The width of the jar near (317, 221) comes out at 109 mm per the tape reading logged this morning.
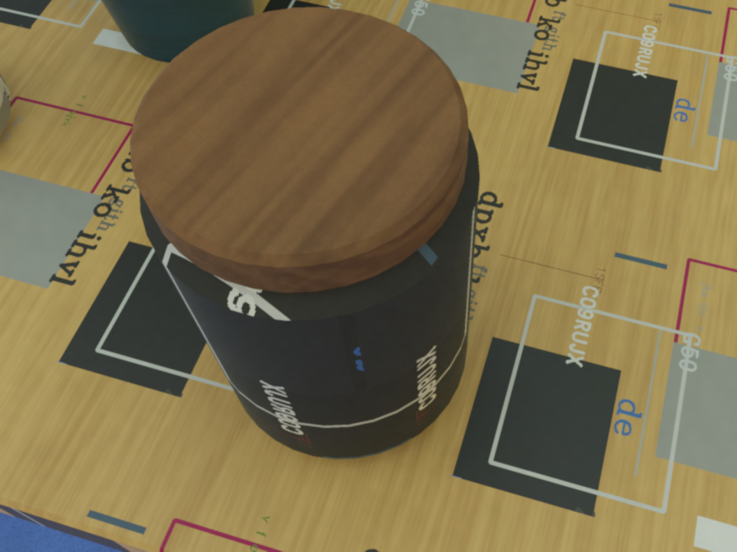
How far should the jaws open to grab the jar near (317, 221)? 109 mm.
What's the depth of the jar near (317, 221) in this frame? 245 mm.
